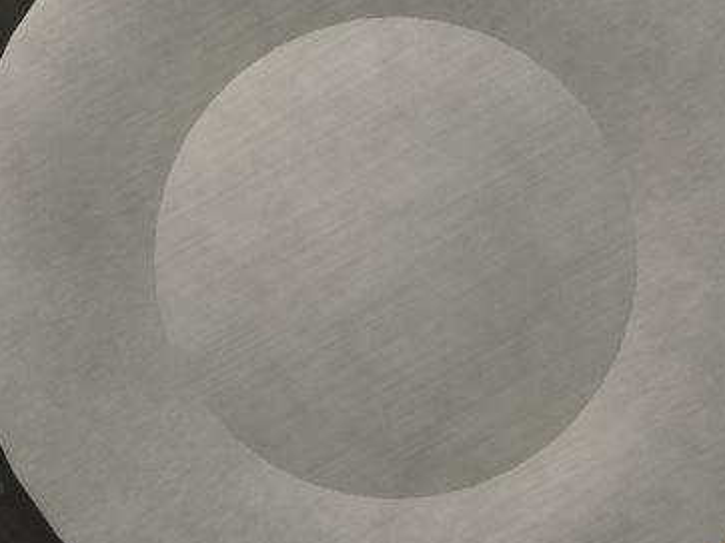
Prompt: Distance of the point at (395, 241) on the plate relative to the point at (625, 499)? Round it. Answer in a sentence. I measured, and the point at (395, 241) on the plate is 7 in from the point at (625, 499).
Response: The vector from the point at (395, 241) on the plate to the point at (625, 499) has a length of 7 in.

